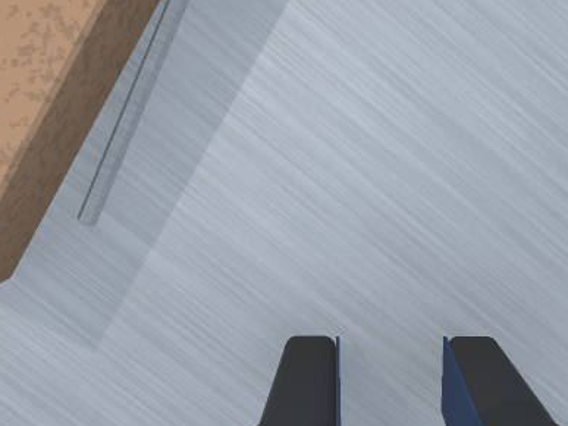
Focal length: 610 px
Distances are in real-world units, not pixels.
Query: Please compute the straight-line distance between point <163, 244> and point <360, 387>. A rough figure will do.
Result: 5 centimetres
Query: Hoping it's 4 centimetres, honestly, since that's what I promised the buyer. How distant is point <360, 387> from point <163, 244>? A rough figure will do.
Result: 5 centimetres
